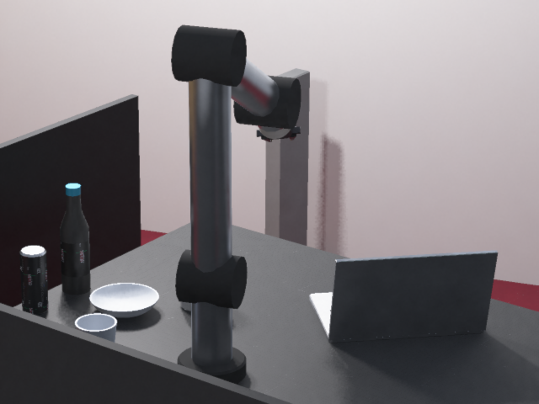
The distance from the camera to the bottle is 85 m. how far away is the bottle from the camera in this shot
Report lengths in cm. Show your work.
85 m can't be right, so I'll go by the picture.
Physical size: about 23.6 cm
Edges: (72, 183), (76, 293)
Size in the image = sqrt((76 - 72)^2 + (293 - 183)^2) = 110 px
Focal length: about 1790 px
Depth = focal length * physical size / size in the image = 1790 * 23.6 / 110 = 384.0 cm
